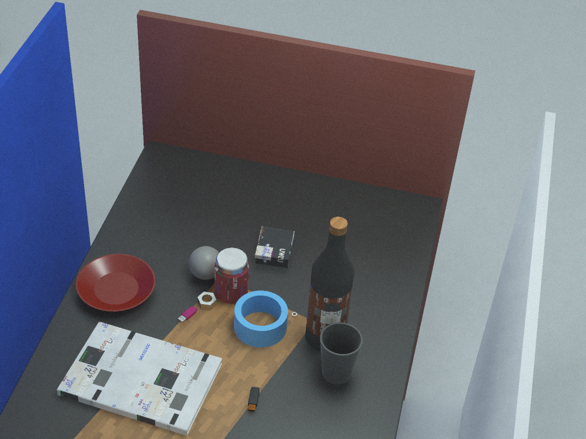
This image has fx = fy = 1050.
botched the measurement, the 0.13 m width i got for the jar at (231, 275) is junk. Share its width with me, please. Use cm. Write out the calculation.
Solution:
Depth: about 200.1 cm
Endpoints: (214, 275), (248, 275)
Span in the image = 248 - 214 = 34 px
Actual span = depth * span in the image / focal length = 200.1 * 34 / 1050 = 6.5 cm
